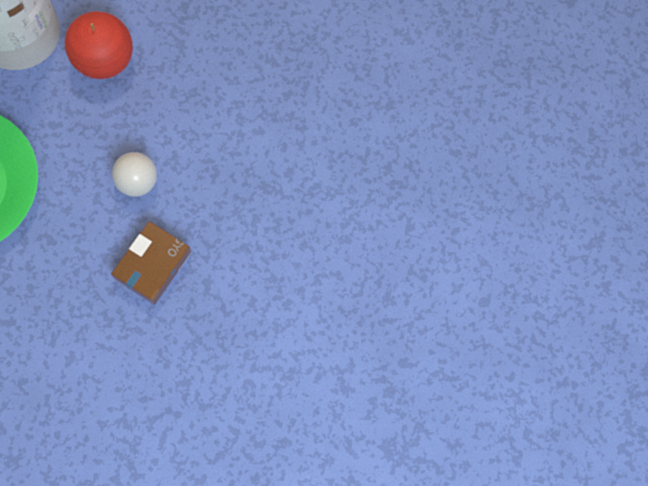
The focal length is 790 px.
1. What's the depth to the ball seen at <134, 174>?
~0.747 m.
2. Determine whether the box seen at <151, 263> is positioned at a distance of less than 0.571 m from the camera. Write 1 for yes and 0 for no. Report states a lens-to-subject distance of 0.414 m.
1
